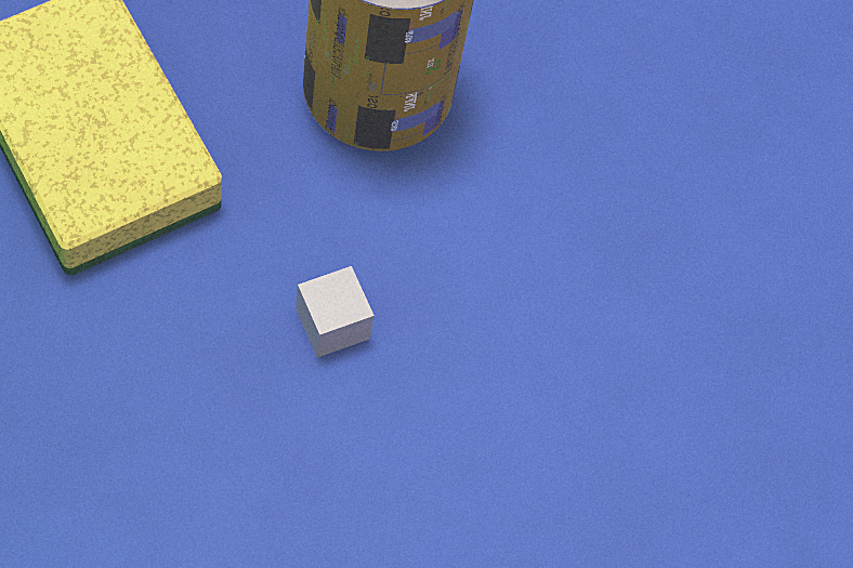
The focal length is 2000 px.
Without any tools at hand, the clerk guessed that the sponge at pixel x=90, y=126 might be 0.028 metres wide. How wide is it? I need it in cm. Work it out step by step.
Distance from the camera: about 83.8 cm
Edge pixels: (9, 165), (169, 83)
Size in the image = sqrt((169 - 9)^2 + (165 - 83)^2) = 180 px
True size = distance from the camera * size in the image / focal length = 83.8 * 180 / 2000 = 7.5 cm
